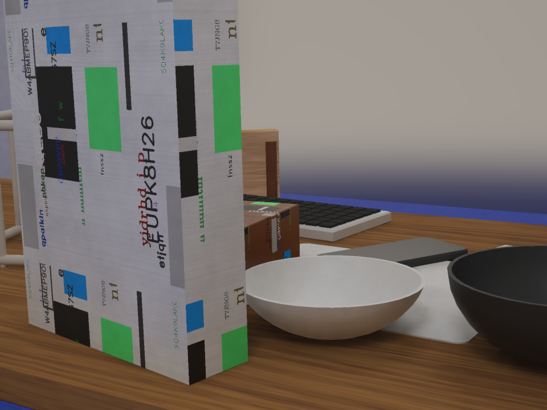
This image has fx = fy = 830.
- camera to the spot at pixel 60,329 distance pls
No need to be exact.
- Approximately 63 cm.
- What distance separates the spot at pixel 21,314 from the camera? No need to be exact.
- The camera is 69 cm from the spot at pixel 21,314.
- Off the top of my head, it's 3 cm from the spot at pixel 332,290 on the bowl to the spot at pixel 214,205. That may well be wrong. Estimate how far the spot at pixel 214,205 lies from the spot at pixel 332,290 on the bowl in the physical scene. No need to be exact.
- approx 19 cm
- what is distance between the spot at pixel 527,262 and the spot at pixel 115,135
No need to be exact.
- I get 33 cm.
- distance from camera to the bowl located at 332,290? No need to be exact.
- Somewhere near 69 cm.
